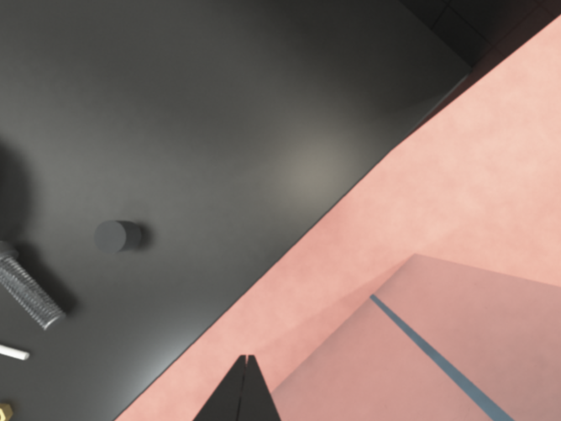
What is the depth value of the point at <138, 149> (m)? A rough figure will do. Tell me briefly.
Roughly 0.31 metres from the viewpoint.

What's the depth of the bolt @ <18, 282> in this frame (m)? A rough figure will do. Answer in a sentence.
I'd estimate 0.29 metres.

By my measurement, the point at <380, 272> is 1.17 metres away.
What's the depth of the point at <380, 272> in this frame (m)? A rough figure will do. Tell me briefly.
According to the information above, 1.17 metres.

